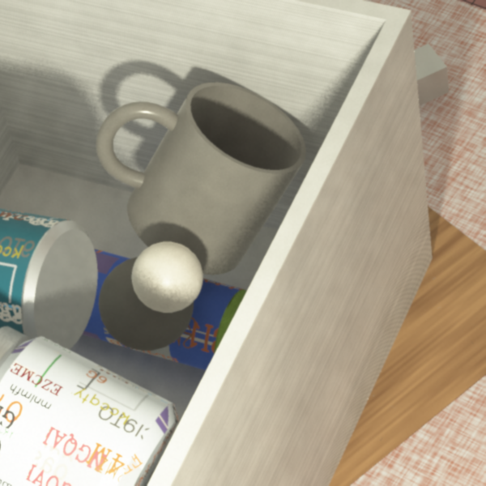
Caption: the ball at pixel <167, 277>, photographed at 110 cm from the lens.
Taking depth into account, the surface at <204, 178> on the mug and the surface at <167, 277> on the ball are 6 cm apart.
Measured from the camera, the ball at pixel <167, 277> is 110 cm away.
